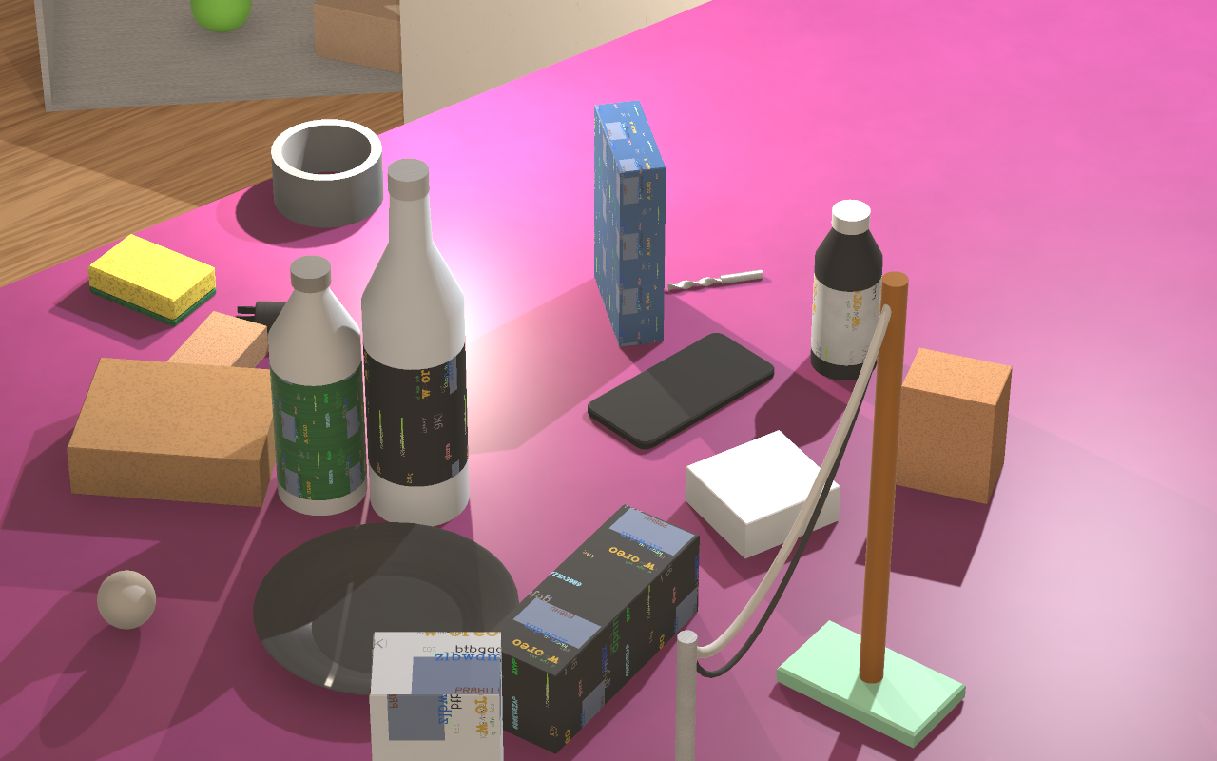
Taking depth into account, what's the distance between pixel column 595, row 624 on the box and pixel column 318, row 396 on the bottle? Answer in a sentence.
A string stretched from pixel column 595, row 624 on the box to pixel column 318, row 396 on the bottle would measure 30 centimetres.
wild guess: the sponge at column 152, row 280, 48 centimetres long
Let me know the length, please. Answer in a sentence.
The span of the sponge at column 152, row 280 along its longest direction is 10 centimetres.
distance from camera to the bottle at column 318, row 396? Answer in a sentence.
Along the camera's viewing axis, the bottle at column 318, row 396 is 276 centimetres out.
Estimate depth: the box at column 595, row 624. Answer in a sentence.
In camera coordinates, the box at column 595, row 624 has a depth of 262 centimetres.
